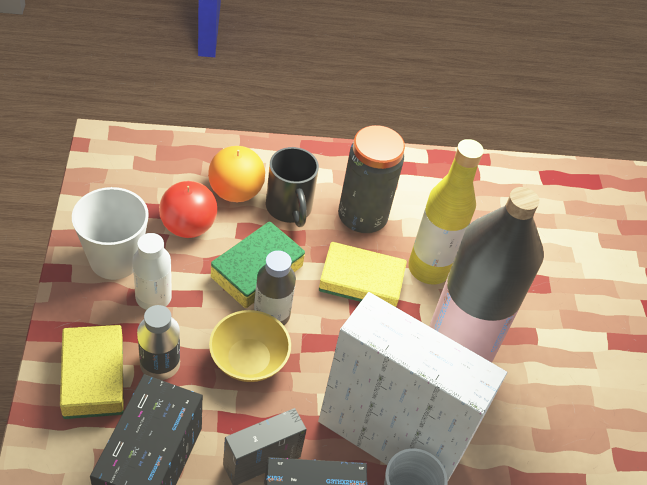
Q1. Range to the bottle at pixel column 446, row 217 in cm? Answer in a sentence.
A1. The depth of the bottle at pixel column 446, row 217 is 110.8 centimeters.

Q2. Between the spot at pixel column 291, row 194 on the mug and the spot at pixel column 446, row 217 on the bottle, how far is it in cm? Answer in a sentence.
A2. In the real scene, the spot at pixel column 446, row 217 on the bottle and the spot at pixel column 291, row 194 on the mug are separated by 22 centimeters, point to point.

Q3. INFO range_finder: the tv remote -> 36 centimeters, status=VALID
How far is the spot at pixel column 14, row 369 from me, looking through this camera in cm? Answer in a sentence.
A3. In camera coordinates, the spot at pixel column 14, row 369 has a depth of 175.4 centimeters.

